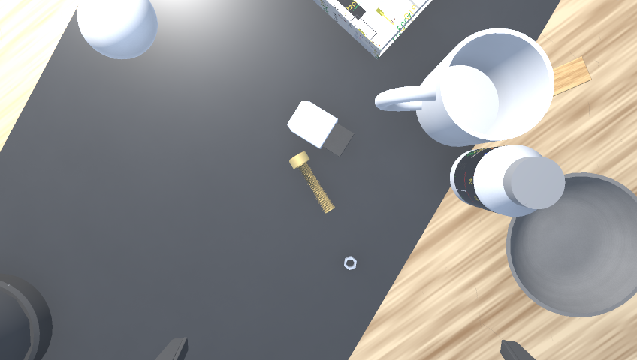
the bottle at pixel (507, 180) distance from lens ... 271 millimeters.
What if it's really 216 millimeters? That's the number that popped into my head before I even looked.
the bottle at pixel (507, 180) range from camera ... 271 millimeters.
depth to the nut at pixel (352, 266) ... 380 millimeters.
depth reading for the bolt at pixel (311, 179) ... 372 millimeters.
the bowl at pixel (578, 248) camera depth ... 373 millimeters.
